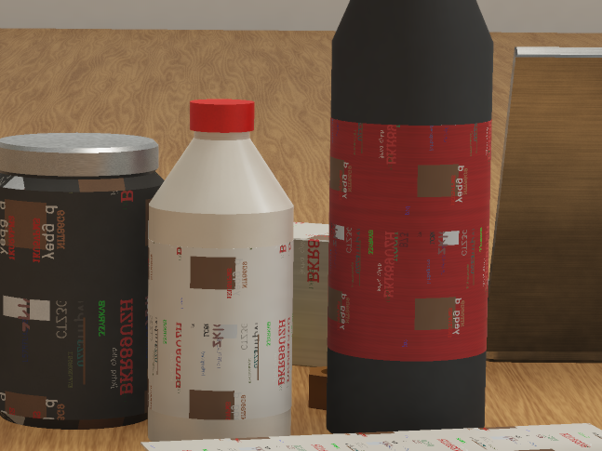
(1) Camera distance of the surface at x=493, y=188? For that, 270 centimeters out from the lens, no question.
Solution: 270 centimeters
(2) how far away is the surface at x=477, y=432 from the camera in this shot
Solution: Roughly 143.4 centimeters
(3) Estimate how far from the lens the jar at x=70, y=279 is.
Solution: Roughly 147.2 centimeters
